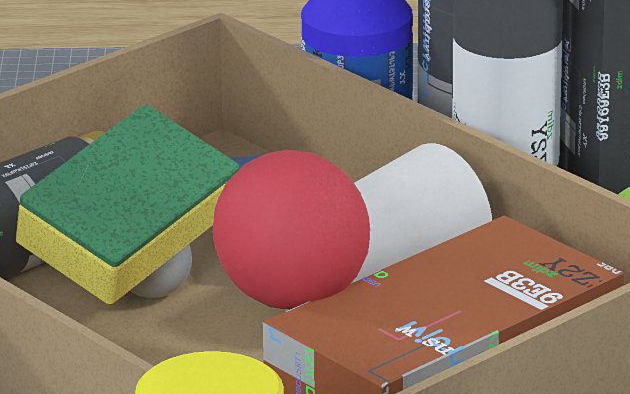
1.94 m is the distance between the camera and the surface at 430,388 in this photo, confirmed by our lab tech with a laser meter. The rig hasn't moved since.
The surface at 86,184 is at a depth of 2.15 m.
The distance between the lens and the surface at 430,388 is 1.94 m.
